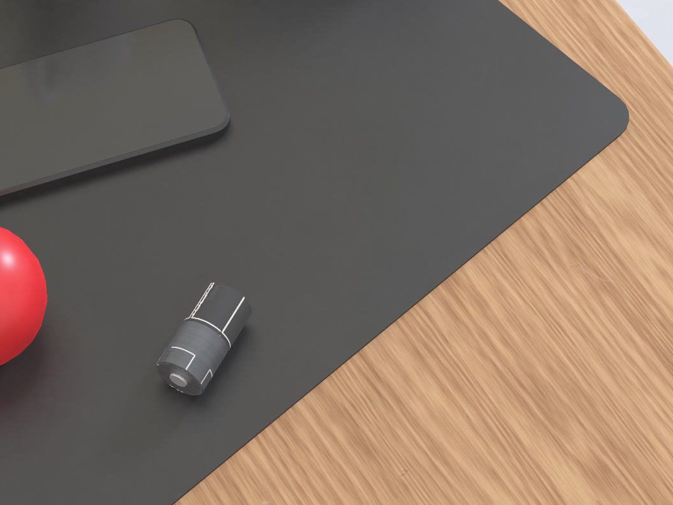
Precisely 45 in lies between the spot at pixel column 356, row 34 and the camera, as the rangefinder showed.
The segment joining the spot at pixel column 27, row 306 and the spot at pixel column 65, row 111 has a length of 5.1 in.
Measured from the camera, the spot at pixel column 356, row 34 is 45 in away.
